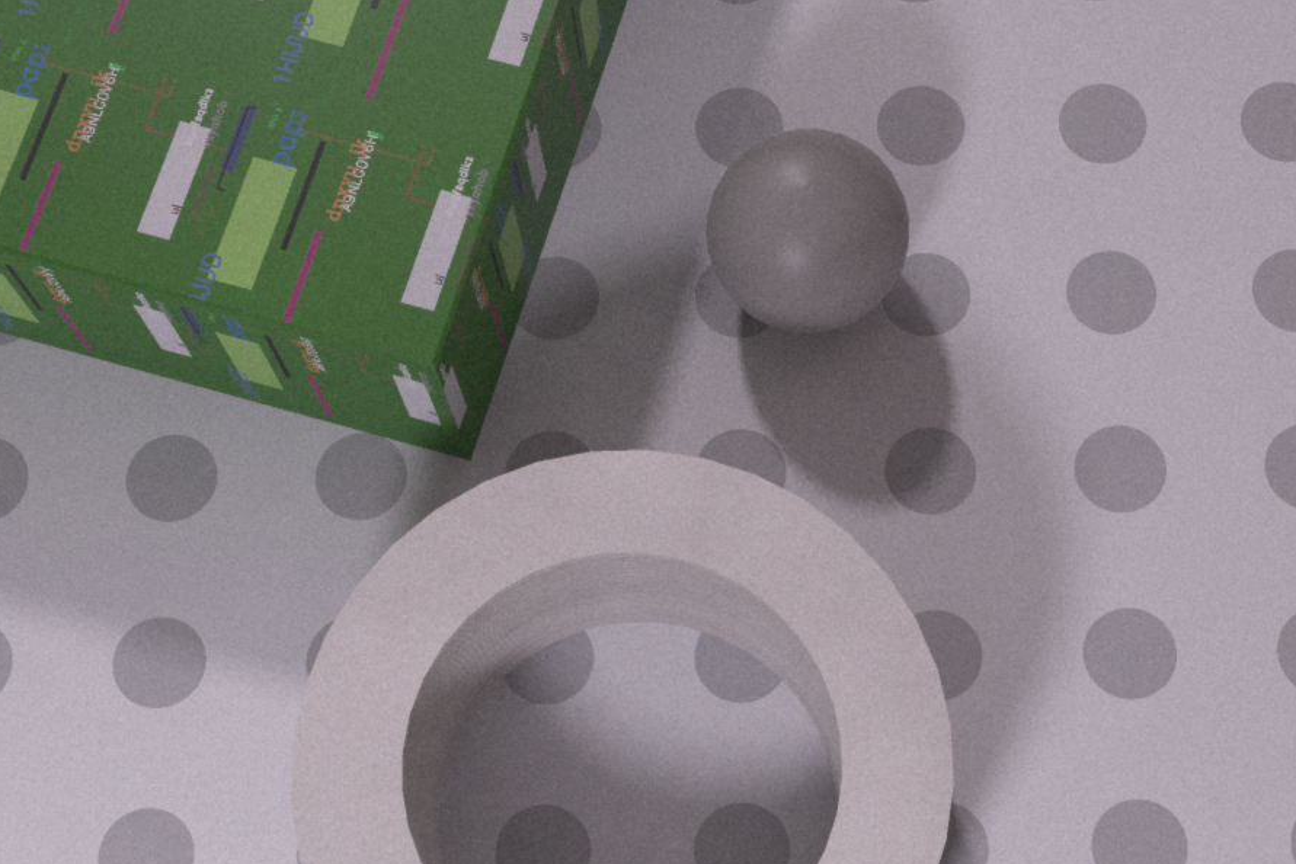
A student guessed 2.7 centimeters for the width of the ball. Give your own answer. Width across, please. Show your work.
Distance from the camera ≈ 49.6 cm
Opposite edges: (707, 230), (908, 230)
Apparent size = 908 - 707 = 201 px
Focal length ≈ 2580 px
Actual size = distance from the camera × apparent size / focal length = 49.6 × 201 / 2580 = 3.9 cm
